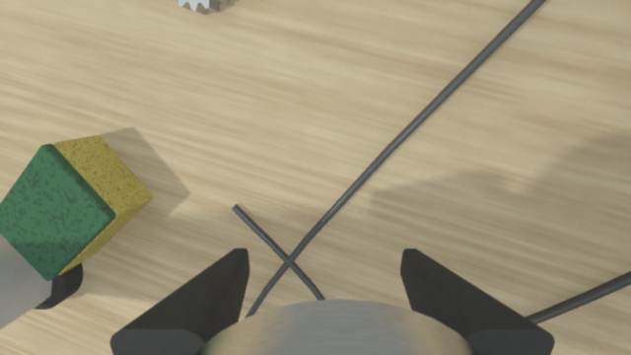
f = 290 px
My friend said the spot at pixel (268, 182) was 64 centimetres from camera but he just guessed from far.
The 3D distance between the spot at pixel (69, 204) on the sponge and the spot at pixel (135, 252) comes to 7.2 centimetres.
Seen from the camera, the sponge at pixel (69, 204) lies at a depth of 18.8 centimetres.
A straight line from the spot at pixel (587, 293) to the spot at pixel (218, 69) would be 25.5 centimetres long.
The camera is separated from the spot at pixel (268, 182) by 19.7 centimetres.
